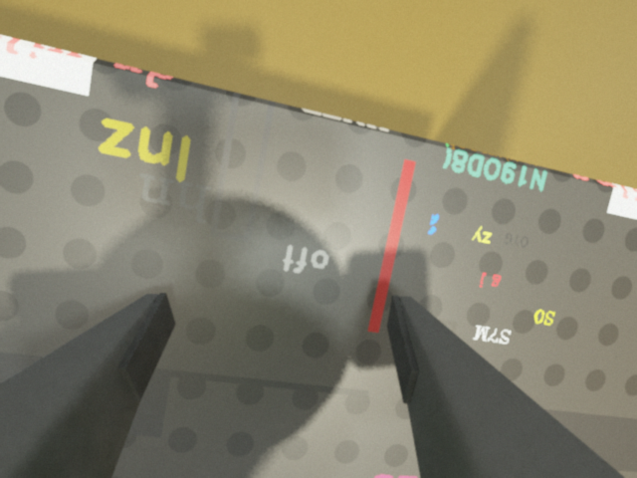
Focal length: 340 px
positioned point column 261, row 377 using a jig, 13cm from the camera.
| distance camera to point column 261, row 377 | 13cm |
